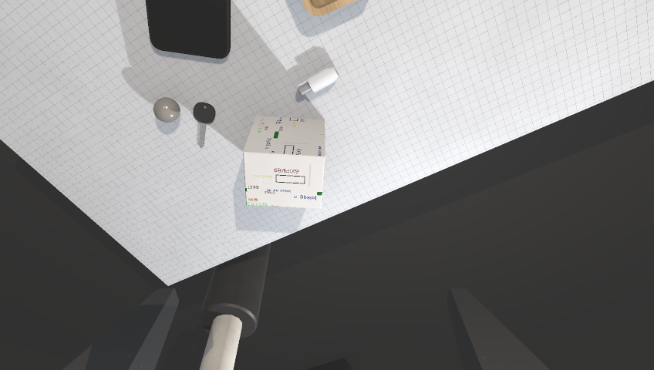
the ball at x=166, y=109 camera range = 384 millimetres
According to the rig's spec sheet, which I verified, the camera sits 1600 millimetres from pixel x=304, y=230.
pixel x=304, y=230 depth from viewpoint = 1600 millimetres
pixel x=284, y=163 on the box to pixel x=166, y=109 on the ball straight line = 136 millimetres
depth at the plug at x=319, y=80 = 369 millimetres
